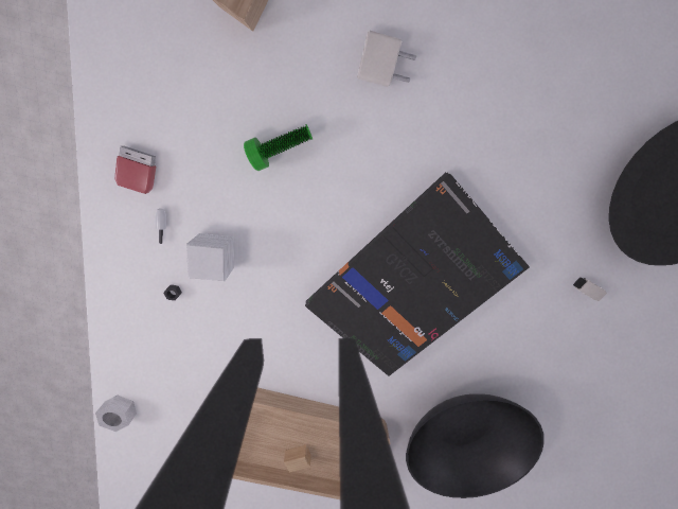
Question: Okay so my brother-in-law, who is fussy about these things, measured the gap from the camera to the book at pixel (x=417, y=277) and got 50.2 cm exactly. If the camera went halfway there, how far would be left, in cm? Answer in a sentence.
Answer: It works out to 25.1 cm.

